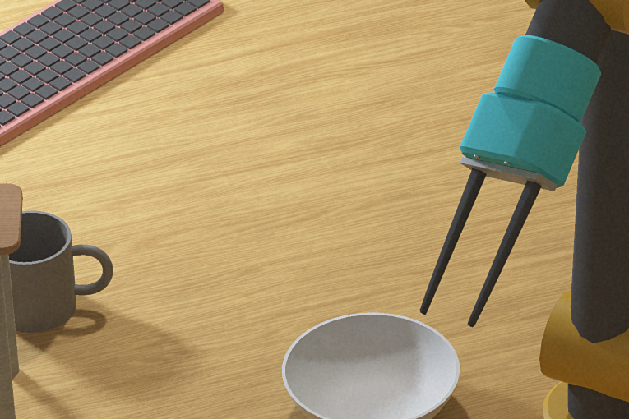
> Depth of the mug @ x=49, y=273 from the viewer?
I'd estimate 3.75 meters.
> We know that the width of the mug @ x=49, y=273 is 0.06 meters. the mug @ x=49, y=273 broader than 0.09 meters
No
